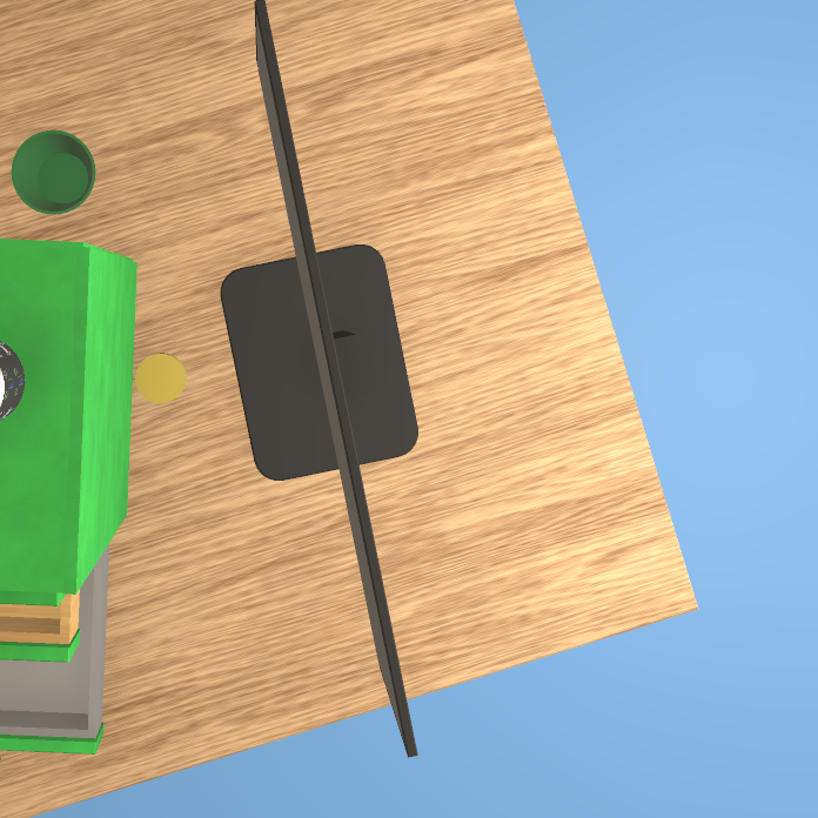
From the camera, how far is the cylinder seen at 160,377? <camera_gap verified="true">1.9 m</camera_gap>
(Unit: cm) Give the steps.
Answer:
Depth = 190.0 cm (your figure)
So the depth is 190.0 cm.
